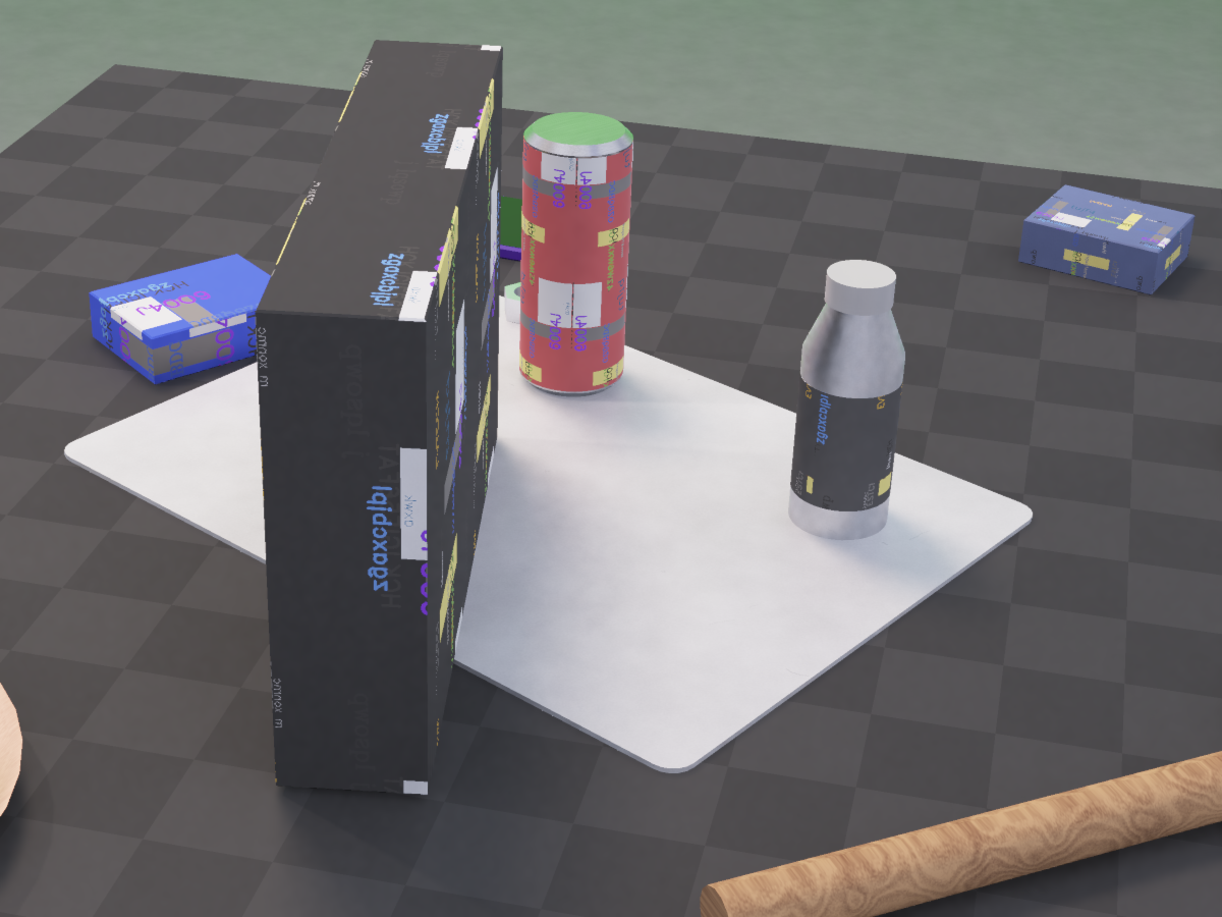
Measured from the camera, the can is 42.5 inches away.
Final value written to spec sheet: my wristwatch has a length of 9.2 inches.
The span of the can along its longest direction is 5.5 inches.
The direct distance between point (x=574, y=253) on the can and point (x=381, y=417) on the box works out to 13.3 inches.
